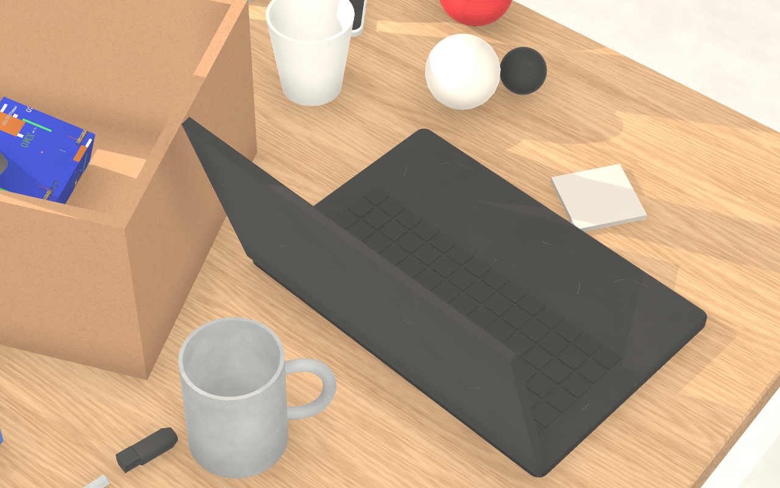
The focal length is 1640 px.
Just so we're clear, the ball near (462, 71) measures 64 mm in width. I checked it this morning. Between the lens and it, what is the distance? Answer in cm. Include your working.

Actual span = 6.4 cm (your figure)
Opposite edges: (436, 98), (489, 45)
Span in the image = √((489 − 436)² + (98 − 45)²) = 75 px
Depth = focal length × actual span ÷ span in the image = 1640 × 6.4 ÷ 75 = 139.9 cm
